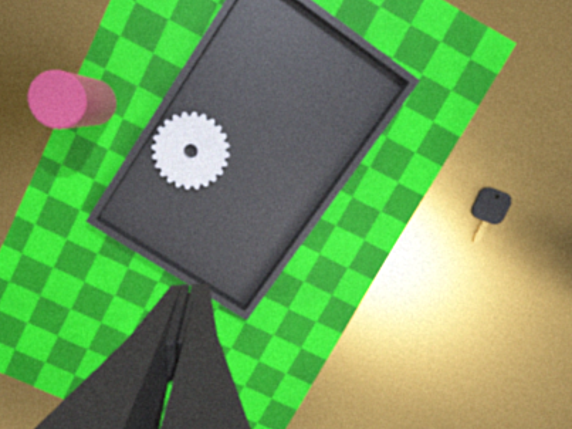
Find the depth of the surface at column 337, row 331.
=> 34.1 centimetres
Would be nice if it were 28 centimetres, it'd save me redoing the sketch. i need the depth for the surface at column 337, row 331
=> 34.1 centimetres
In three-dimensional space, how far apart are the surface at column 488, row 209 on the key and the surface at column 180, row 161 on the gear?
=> 24.3 centimetres
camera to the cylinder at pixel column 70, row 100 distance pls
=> 20.2 centimetres
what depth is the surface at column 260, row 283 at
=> 31.5 centimetres
